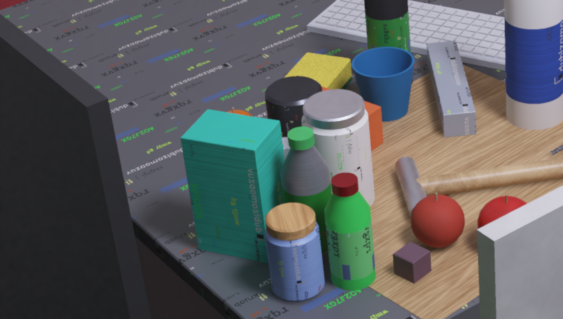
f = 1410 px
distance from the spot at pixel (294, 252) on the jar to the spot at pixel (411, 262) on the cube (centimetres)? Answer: 14 centimeters or so.
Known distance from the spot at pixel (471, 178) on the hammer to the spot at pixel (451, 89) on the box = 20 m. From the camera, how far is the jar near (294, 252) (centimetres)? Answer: Its depth is about 156 centimeters.
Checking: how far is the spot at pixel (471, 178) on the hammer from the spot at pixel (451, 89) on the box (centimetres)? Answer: Roughly 20 centimeters. The 20 m figure must have the wrong number or unit.
